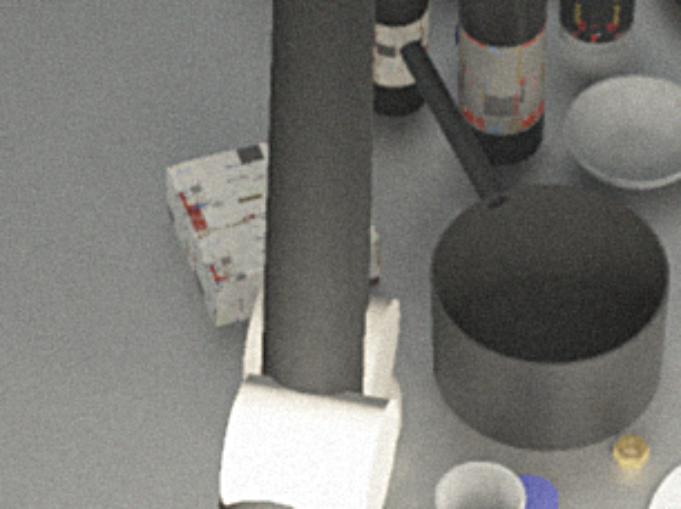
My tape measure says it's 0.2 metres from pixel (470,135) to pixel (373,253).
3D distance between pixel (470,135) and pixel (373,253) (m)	0.2
